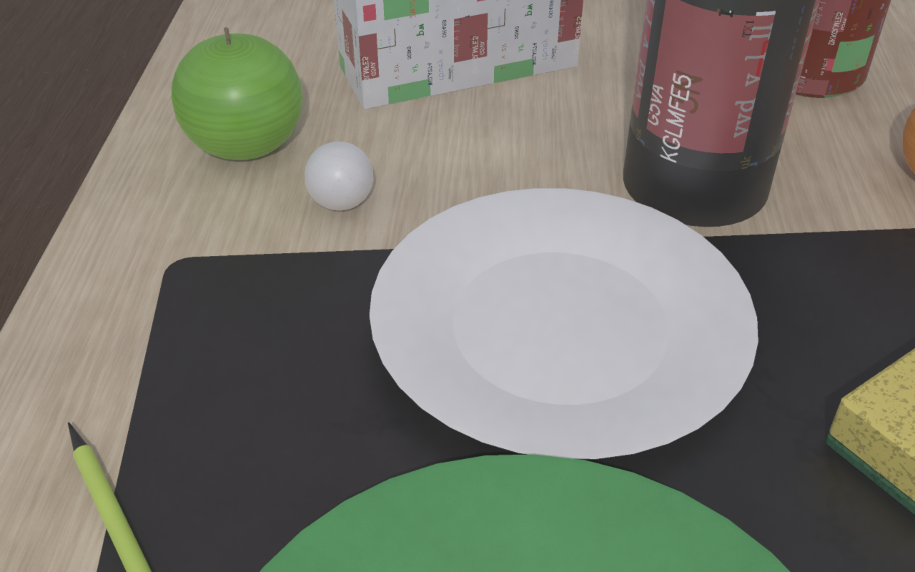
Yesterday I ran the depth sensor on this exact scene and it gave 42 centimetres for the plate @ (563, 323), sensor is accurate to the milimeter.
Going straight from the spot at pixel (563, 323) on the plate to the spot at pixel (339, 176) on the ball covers 12 centimetres.
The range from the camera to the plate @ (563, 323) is 42 centimetres.
